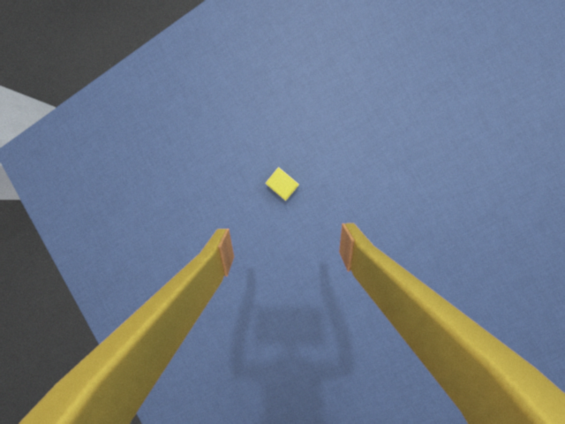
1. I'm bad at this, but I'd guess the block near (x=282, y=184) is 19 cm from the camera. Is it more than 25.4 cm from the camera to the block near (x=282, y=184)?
no
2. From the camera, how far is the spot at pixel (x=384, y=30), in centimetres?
19.5 cm
